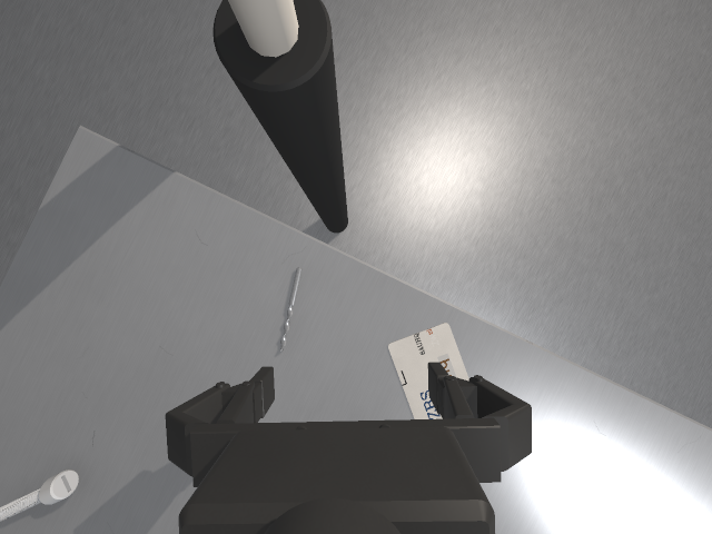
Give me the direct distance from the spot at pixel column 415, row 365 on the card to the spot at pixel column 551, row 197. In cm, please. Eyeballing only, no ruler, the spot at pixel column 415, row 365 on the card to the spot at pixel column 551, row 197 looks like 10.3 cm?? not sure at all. 112.4
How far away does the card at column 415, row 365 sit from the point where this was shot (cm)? 21.4
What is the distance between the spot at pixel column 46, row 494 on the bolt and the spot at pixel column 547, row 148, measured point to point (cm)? 142.2
